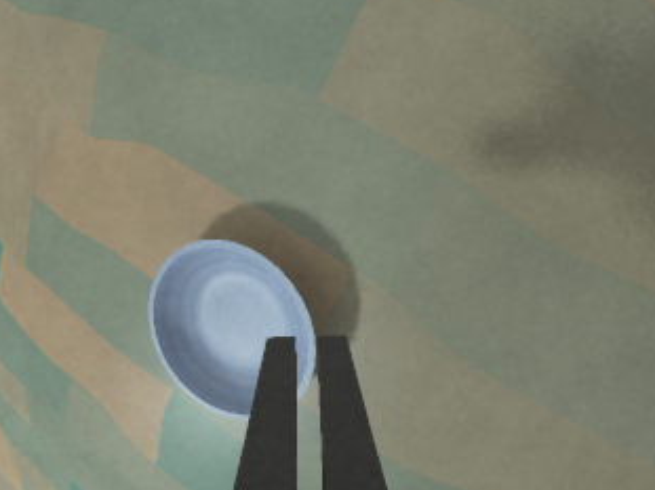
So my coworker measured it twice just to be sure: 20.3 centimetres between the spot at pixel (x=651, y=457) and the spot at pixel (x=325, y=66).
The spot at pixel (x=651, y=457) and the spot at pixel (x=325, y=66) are 20.3 centimetres apart.
